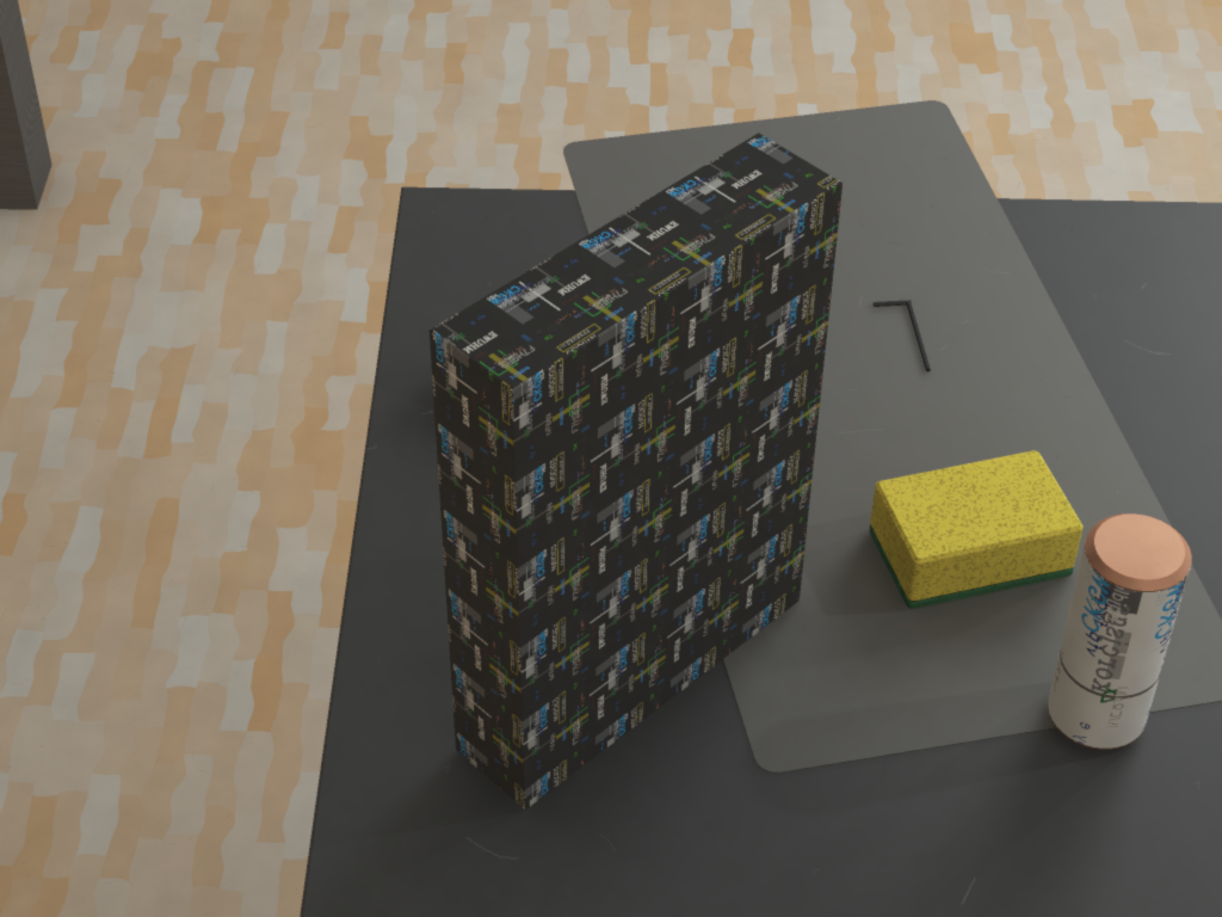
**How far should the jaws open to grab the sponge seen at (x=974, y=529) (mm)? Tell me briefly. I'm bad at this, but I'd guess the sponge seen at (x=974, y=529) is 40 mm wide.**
Probably around 75 mm.

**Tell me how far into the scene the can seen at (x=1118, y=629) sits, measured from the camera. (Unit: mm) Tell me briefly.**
It's 1119 mm away.

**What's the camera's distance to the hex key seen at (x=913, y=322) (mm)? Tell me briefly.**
Its depth is about 1432 mm.

